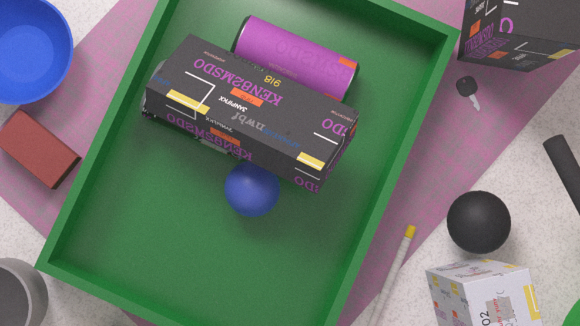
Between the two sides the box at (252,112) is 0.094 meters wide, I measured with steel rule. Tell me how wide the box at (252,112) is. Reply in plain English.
You said it's 0.094 meters.
